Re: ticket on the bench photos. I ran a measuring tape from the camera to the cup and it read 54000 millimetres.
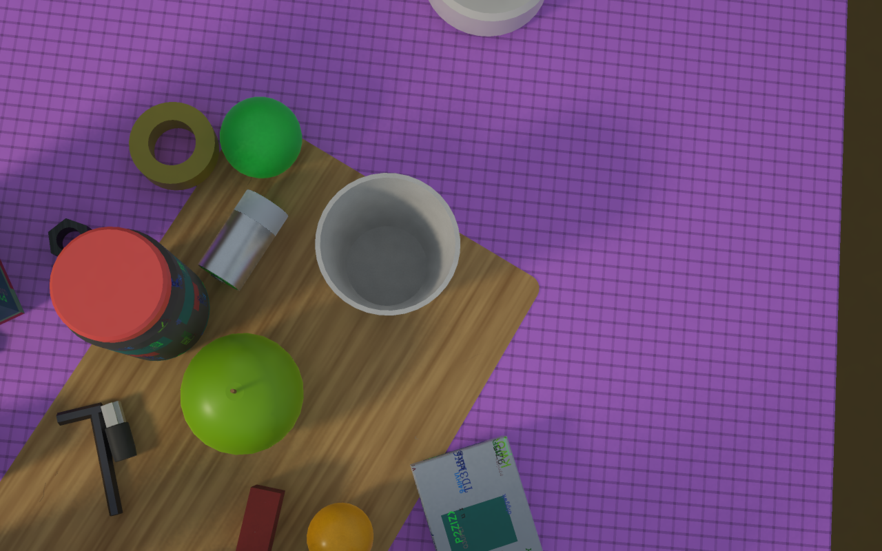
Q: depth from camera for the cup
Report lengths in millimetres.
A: I think there's been a mix-up: it looks like 688 millimetres, not 54000 millimetres.
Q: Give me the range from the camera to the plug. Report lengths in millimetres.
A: 648 millimetres
